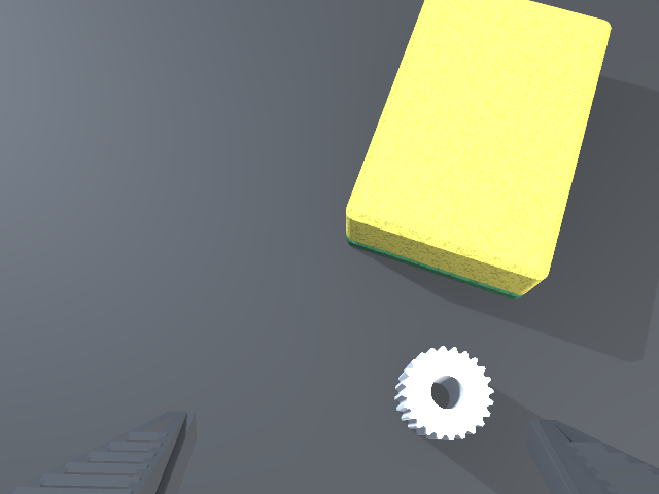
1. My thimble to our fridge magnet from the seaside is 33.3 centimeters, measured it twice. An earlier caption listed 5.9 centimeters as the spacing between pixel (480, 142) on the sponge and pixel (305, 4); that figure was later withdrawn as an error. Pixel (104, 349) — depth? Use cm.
approx. 18.7 centimeters
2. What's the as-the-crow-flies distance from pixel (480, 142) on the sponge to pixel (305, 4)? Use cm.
approx. 10 centimeters
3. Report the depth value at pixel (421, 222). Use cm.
approx. 16.6 centimeters
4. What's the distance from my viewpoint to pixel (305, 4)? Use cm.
approx. 22.7 centimeters
